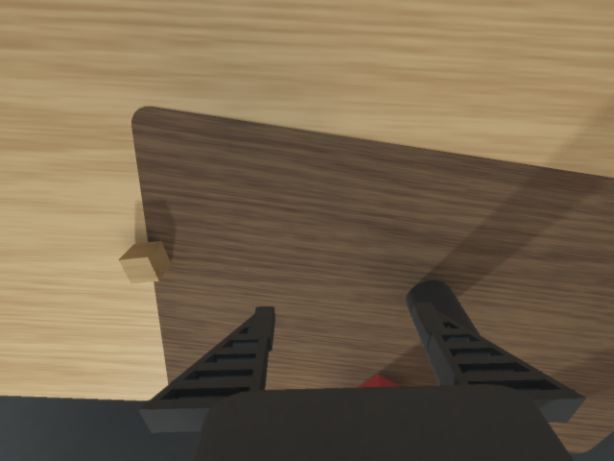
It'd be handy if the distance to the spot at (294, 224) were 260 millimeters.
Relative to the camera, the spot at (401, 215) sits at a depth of 197 millimeters.
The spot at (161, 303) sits 238 millimeters from the camera.
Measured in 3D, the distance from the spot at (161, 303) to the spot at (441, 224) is 224 millimeters.
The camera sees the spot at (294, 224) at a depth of 201 millimeters.
